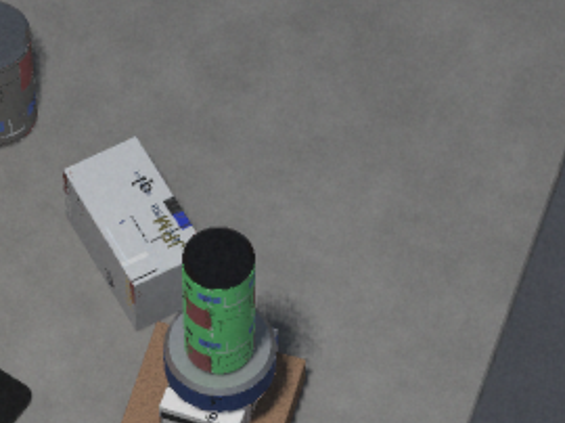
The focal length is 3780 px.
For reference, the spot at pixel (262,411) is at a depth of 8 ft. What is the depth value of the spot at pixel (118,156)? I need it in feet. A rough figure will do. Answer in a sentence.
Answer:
The distance between the lens and the spot at pixel (118,156) is 8 ft.
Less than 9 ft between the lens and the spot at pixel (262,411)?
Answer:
Yes.
